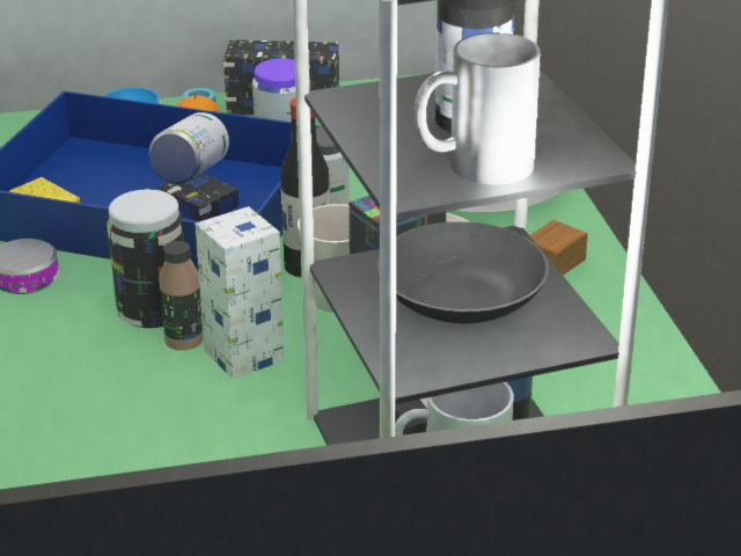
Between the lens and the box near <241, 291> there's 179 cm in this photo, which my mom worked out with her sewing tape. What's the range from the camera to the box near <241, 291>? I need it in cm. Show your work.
Depth ≈ 179.0 cm, as given
There's nothing to calculate: the depth is 179.0 cm.
